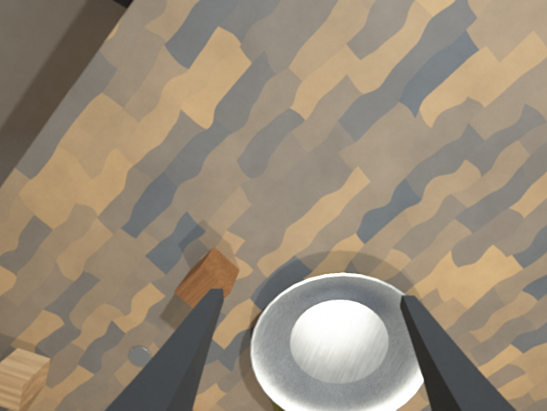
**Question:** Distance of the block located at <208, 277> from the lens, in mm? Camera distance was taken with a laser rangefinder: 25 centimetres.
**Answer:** 250 mm

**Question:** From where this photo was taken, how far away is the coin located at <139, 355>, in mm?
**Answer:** Approximately 321 mm

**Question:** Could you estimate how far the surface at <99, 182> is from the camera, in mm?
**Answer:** Approximately 278 mm

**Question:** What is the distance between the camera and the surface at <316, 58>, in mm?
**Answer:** Approximately 234 mm

